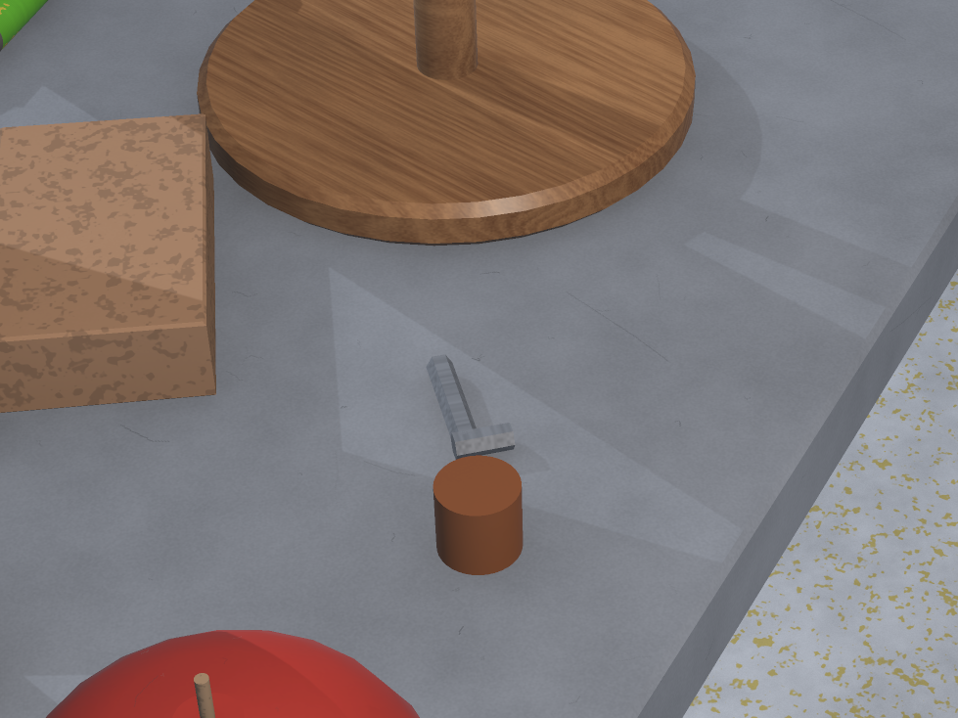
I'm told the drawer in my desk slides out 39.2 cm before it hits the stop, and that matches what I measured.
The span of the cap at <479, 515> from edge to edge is 2 cm.
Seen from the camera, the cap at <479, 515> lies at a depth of 49.1 cm.
